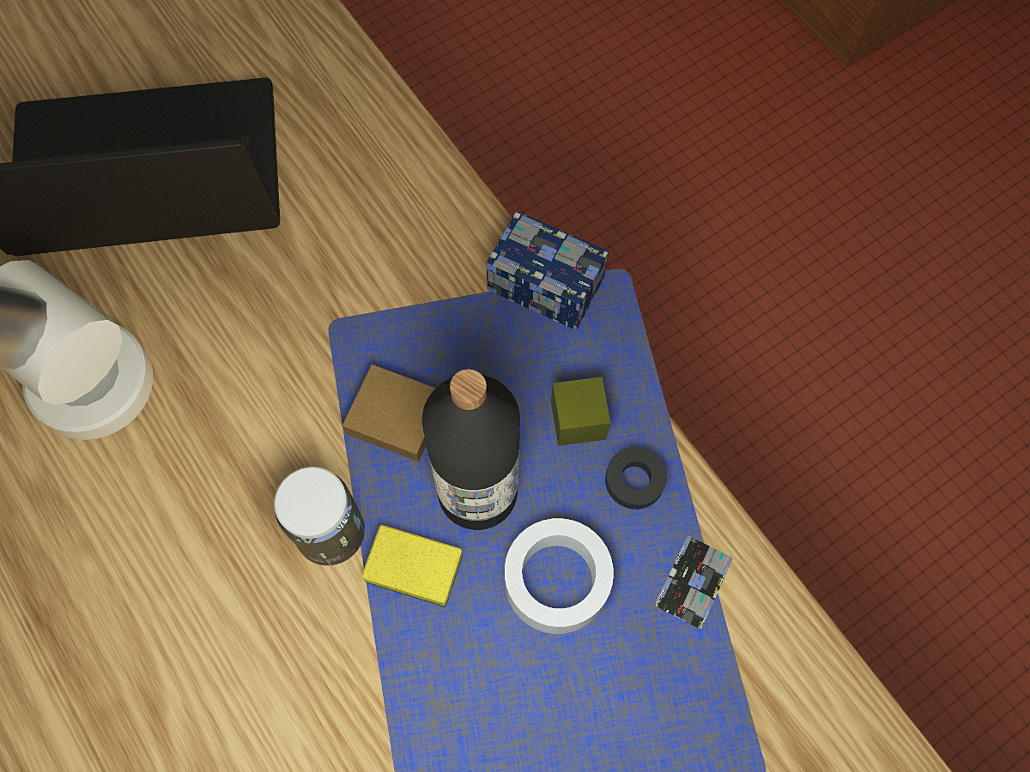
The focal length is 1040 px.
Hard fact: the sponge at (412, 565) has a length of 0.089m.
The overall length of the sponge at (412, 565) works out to 0.089m.
